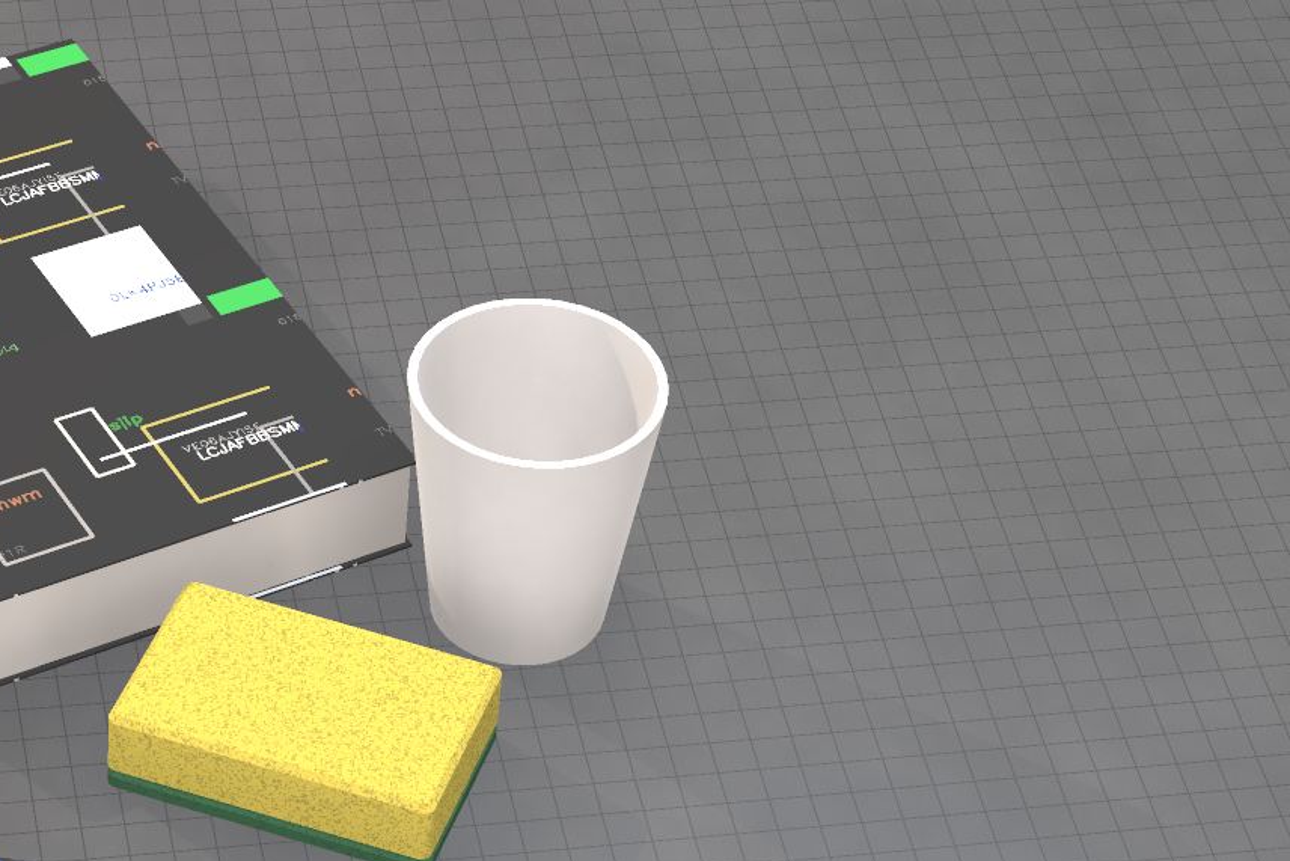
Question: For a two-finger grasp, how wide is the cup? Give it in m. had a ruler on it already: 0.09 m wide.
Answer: 0.09 m, as you mentioned.

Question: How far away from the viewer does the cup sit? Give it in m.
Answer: 1.82 m from the camera.

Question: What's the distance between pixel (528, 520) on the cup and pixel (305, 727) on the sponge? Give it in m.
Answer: 0.12 m

